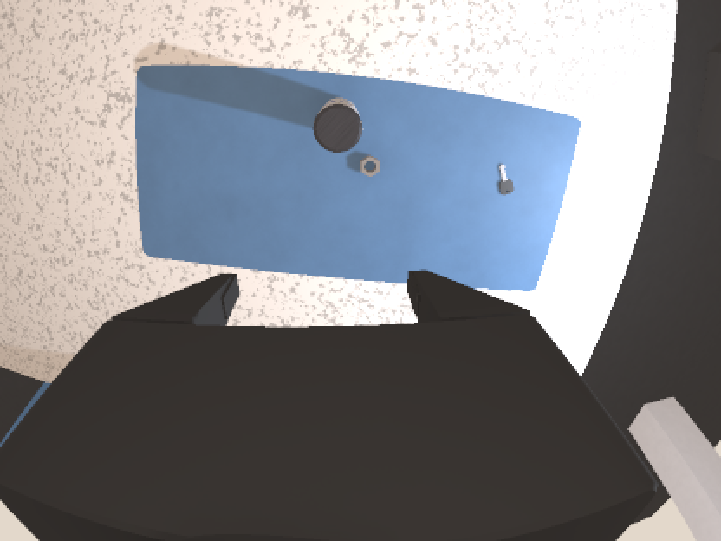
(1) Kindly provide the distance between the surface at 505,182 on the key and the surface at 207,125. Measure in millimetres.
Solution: 454 mm
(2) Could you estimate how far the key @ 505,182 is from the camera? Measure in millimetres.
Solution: 558 mm
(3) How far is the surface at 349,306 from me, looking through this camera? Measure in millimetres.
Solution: 653 mm
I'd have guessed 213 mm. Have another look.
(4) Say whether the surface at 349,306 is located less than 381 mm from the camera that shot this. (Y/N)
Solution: N
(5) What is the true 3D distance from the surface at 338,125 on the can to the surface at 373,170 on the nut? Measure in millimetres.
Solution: 155 mm
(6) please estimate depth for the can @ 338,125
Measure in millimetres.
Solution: 387 mm
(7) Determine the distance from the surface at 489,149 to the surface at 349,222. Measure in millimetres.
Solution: 239 mm
